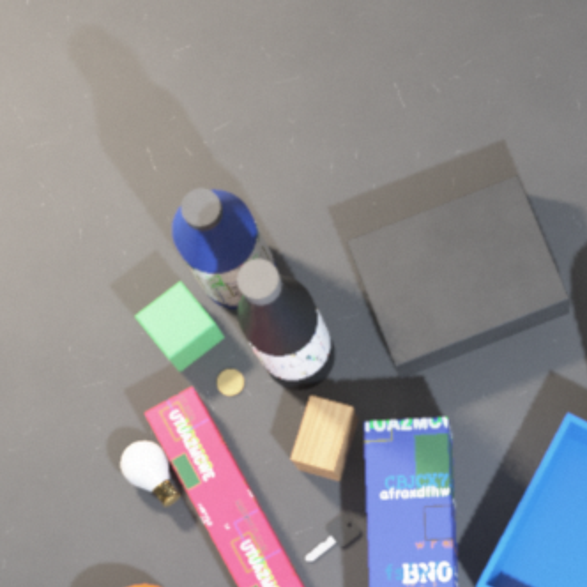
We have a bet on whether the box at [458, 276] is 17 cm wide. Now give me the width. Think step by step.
Depth: about 166.9 cm
Edge pixels: (373, 310), (546, 242)
Span in pixels = sqrt((546 - 373)^2 + (310 - 242)^2) = 186 px
Focal length: about 2030 px
True span = depth * span in pixels / focal length = 166.9 * 186 / 2030 = 15.3 cm
